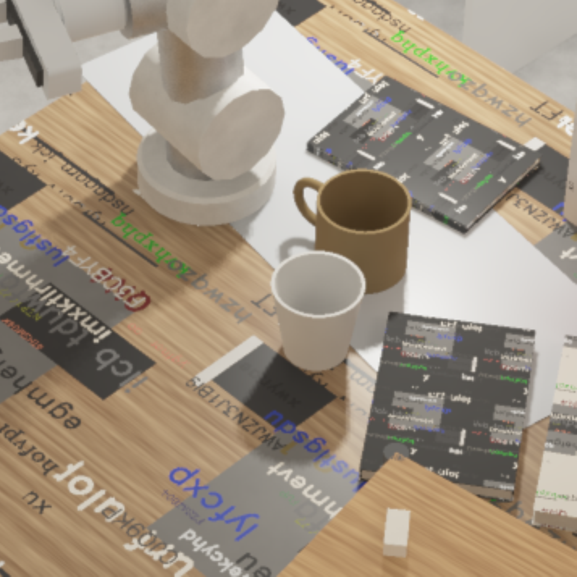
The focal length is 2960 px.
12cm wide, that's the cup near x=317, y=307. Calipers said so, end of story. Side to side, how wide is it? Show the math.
True span = 12.0 cm (your figure)
So the width is 12.0 cm.
